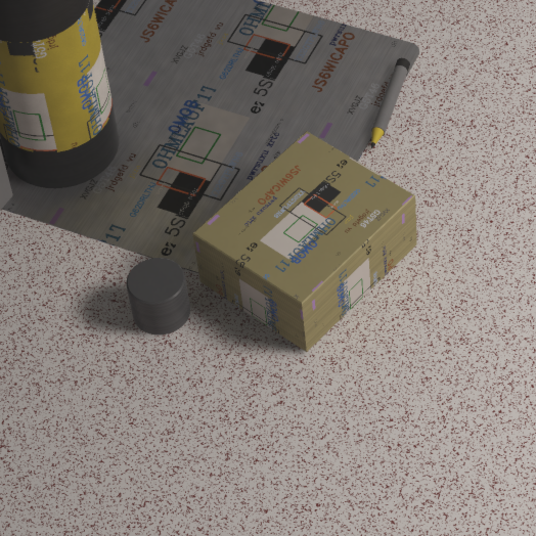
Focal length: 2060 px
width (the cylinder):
0.04 metres
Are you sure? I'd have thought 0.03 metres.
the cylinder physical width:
0.04 metres
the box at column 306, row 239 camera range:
1.42 metres
